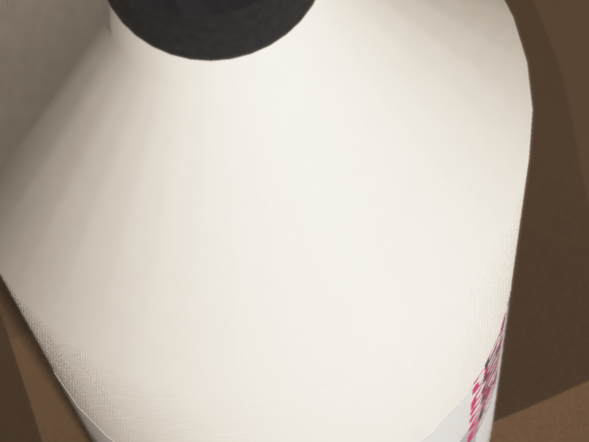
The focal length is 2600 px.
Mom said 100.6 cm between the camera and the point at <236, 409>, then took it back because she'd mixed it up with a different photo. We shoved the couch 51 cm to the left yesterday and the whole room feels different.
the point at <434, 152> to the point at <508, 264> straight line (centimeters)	5.5
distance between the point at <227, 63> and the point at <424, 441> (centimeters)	14.5
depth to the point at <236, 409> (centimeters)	39.4
